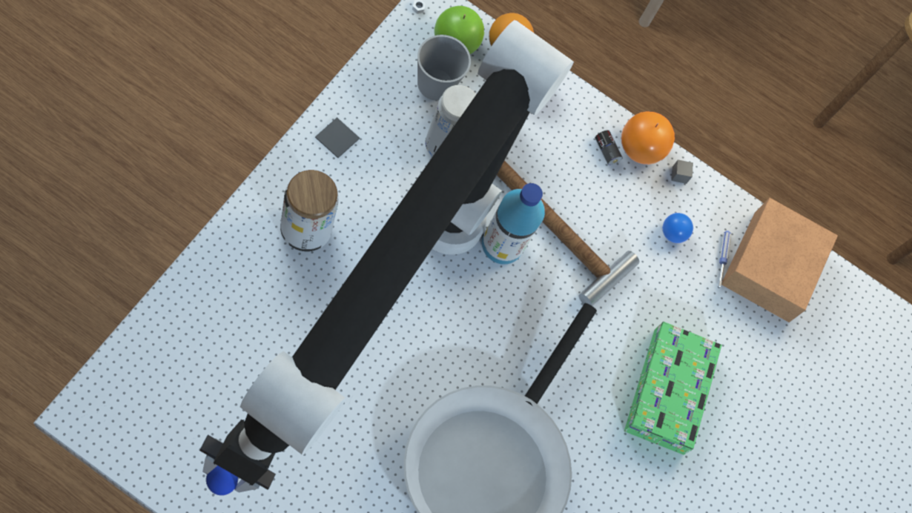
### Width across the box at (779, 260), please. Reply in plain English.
In reality, the box at (779, 260) is 0.13 m wide.

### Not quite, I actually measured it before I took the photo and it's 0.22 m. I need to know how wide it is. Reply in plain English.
The true width of the box at (779, 260) is 0.22 m.

